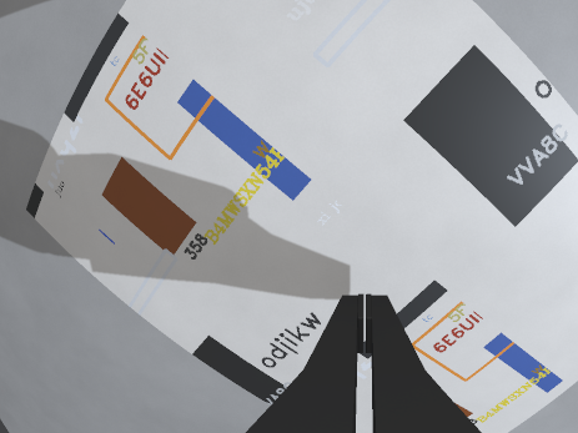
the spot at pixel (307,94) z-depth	146 millimeters
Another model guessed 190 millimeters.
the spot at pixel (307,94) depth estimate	146 millimeters
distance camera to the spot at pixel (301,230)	167 millimeters
